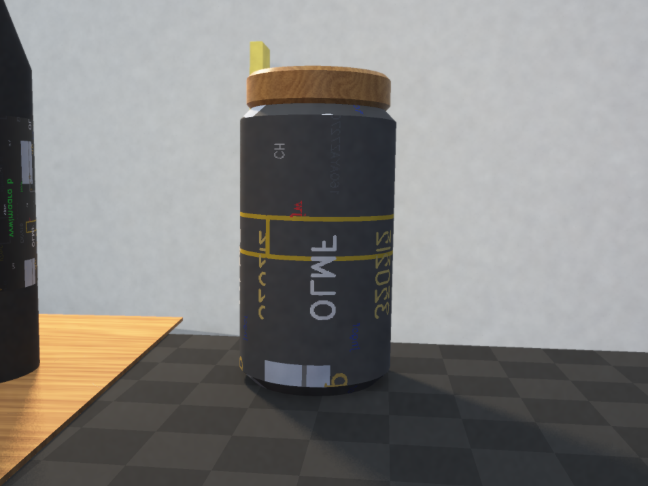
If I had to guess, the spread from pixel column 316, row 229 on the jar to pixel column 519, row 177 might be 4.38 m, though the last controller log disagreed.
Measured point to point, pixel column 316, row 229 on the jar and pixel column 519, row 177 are 3.1 m apart.
